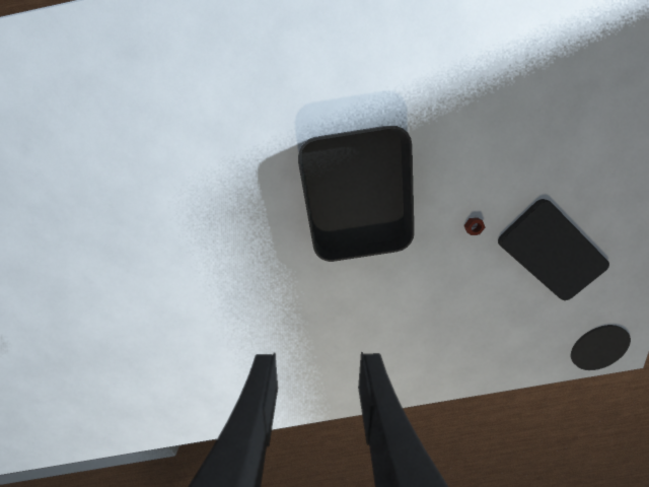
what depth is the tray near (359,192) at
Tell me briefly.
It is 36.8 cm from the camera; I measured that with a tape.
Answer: 36.8 cm from the camera.
